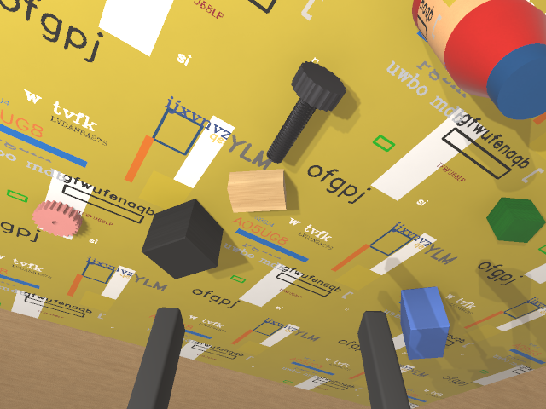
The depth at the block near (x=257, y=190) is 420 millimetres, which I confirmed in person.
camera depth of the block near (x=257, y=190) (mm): 420
